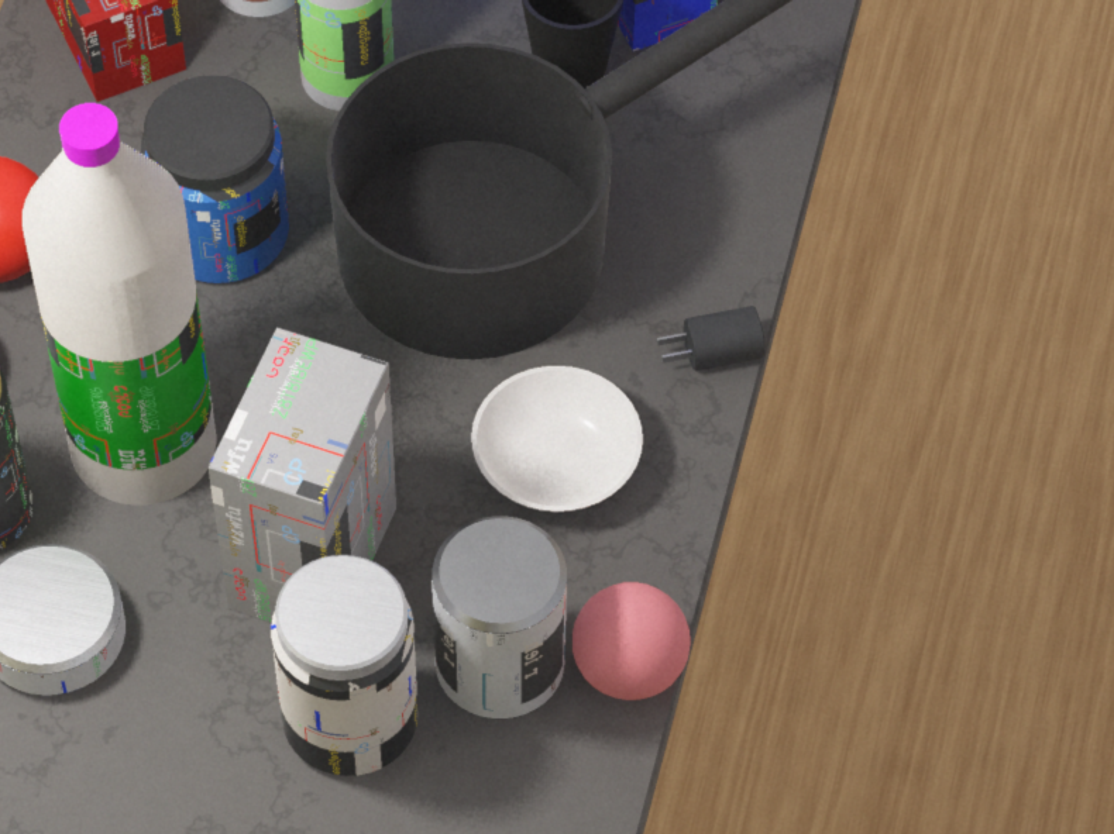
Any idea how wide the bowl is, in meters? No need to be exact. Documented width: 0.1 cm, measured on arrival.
About 0.1 metres, going by the photo. Is 0.1 cm a typo?

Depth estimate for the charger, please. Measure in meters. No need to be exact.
around 2 metres

